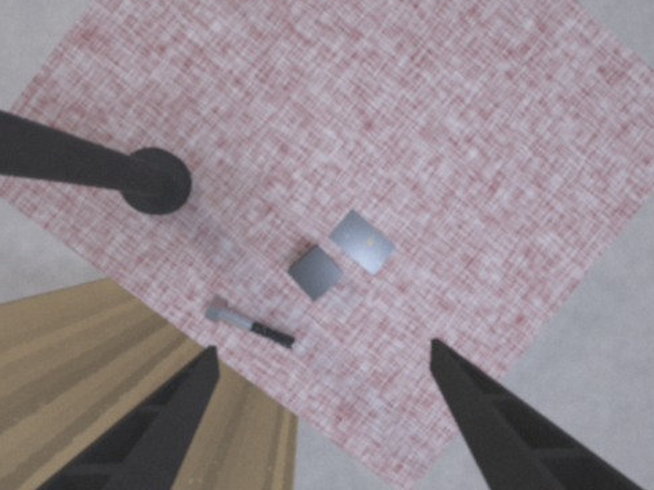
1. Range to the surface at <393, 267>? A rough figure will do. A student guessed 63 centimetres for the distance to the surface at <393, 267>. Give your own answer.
42 centimetres.
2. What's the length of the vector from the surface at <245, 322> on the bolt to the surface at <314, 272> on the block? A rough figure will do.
12 centimetres.
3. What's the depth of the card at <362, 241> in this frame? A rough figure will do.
41 centimetres.
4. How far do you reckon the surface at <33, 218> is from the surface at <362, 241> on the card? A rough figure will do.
46 centimetres.
